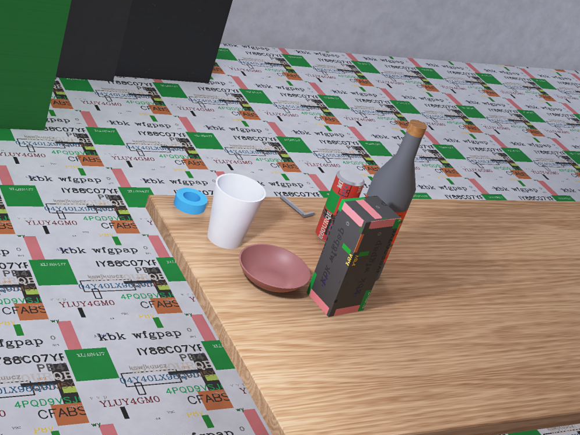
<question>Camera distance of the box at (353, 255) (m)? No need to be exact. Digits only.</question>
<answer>1.7</answer>
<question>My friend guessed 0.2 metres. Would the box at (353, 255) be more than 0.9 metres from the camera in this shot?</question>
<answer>yes</answer>
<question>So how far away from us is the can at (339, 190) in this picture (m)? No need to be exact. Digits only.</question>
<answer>1.9</answer>
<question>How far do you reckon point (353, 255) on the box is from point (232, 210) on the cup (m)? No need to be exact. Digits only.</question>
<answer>0.2</answer>
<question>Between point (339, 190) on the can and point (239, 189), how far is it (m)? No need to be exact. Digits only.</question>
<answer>0.2</answer>
